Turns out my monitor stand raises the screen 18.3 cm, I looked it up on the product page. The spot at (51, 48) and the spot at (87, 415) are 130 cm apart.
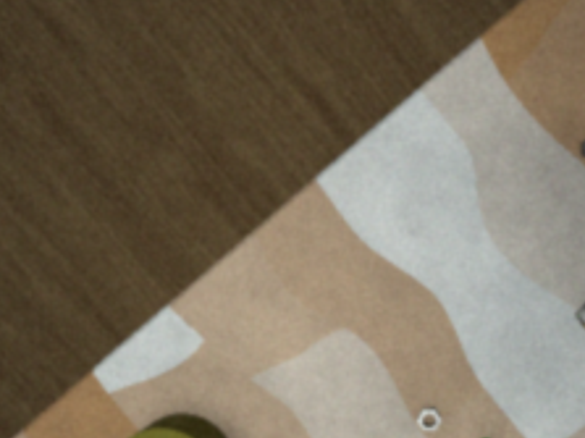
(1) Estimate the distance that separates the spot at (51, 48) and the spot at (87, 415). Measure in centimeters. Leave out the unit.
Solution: 130
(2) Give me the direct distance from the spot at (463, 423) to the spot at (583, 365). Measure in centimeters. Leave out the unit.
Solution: 7.9
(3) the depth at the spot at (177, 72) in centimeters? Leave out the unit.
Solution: 136.3
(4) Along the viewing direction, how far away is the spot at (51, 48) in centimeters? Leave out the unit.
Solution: 145.4
